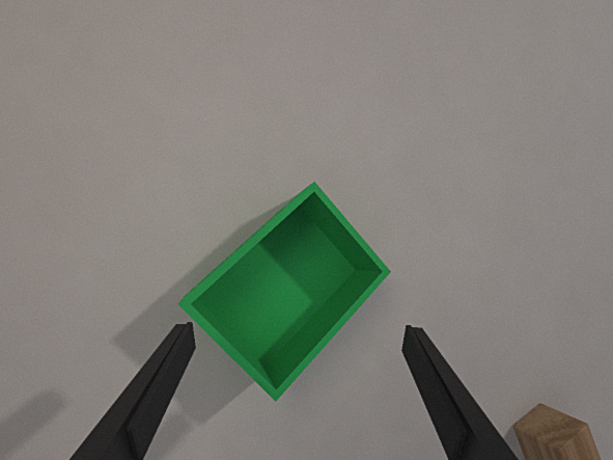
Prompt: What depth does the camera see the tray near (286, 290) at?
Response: 19.7 cm

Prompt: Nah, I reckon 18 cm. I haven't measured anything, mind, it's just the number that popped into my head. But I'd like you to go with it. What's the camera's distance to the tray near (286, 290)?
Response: 19.7 cm

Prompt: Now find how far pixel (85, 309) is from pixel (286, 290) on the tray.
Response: 11.5 cm

